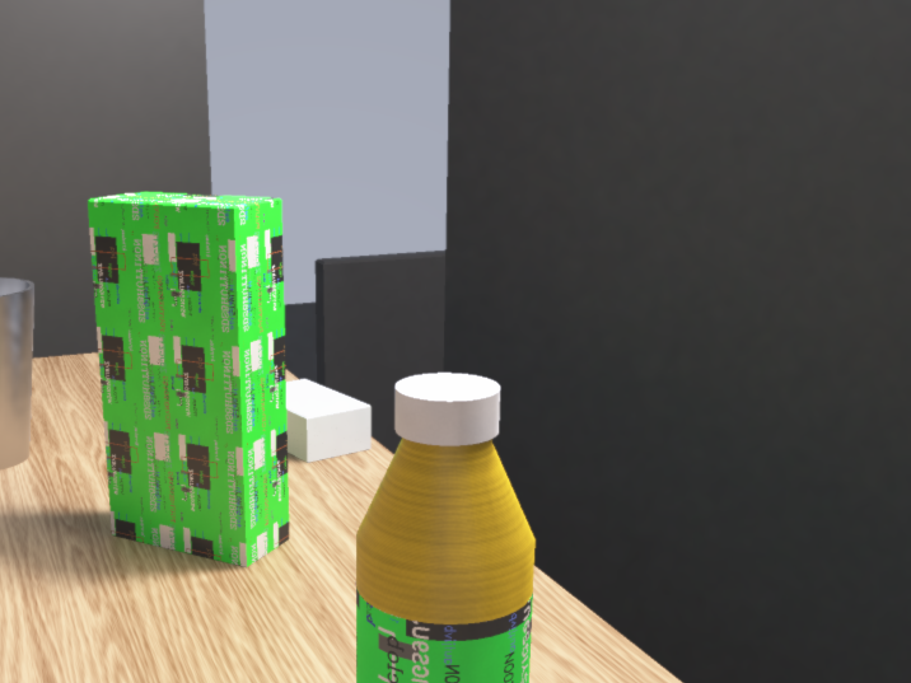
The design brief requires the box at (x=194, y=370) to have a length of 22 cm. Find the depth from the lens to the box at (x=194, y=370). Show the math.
Physical size ≈ 18.4 cm
Edges: (184, 195), (193, 553)
Size in pixels = sqrt((193 - 184)^2 + (553 - 195)^2) = 358 px
Focal length ≈ 1130 px
Depth = focal length * physical size / size in pixels = 1130 * 18.4 / 358 = 58.1 cm
